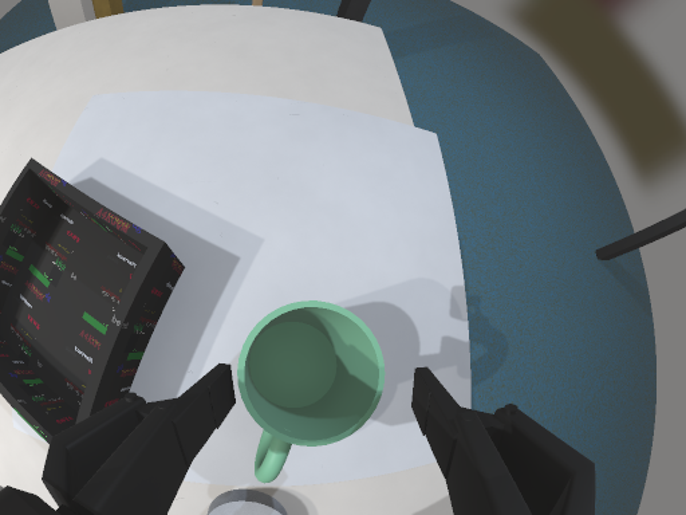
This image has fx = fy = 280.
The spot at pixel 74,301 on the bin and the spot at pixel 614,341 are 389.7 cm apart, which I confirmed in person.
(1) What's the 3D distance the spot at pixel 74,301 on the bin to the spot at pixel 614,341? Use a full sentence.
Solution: Going straight from the spot at pixel 74,301 on the bin to the spot at pixel 614,341 covers 389.7 cm.
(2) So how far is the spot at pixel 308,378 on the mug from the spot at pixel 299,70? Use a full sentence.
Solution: The spot at pixel 308,378 on the mug and the spot at pixel 299,70 are 43.2 cm apart.
